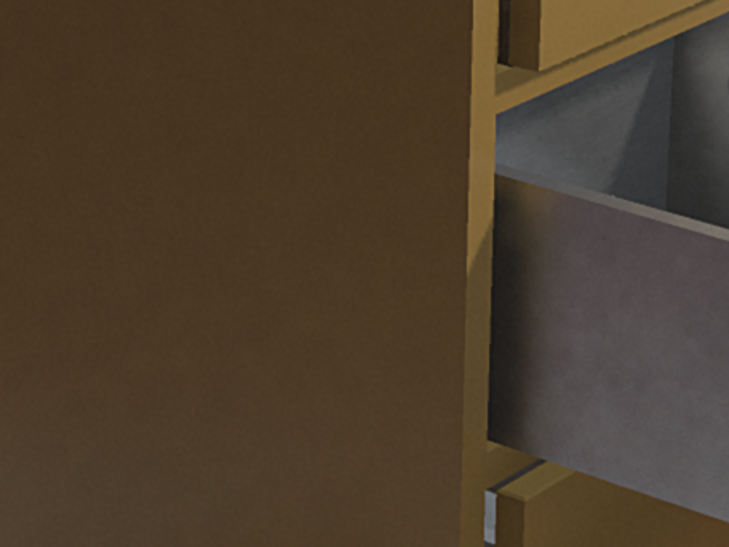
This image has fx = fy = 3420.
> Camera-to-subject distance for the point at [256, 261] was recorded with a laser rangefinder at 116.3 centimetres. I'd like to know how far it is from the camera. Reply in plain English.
The camera is 116.3 centimetres from the point at [256, 261].
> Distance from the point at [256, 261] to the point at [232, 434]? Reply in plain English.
Straight line: 6.9 centimetres.
